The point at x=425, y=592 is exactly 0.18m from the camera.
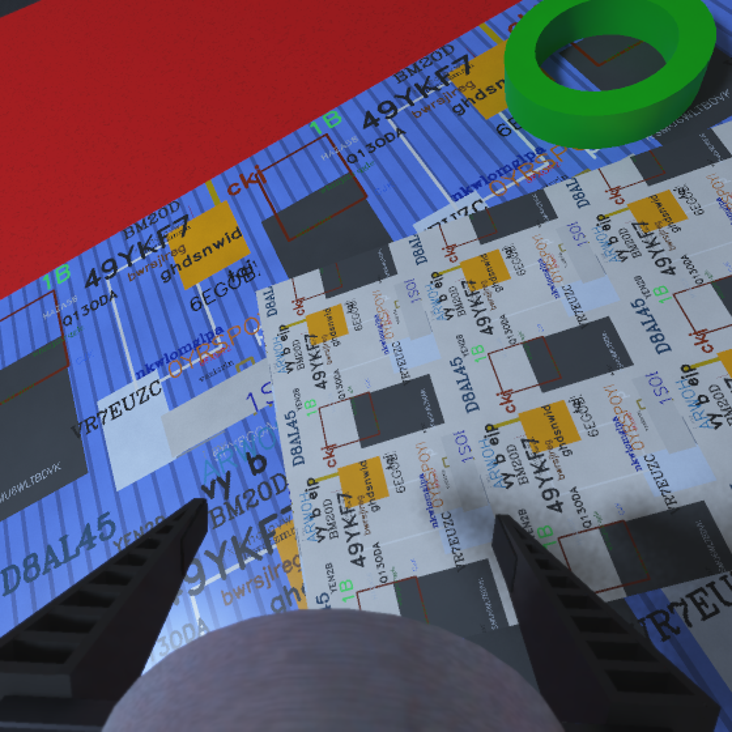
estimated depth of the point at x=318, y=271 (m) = 0.24
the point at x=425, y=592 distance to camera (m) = 0.18
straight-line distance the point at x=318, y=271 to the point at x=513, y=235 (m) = 0.09
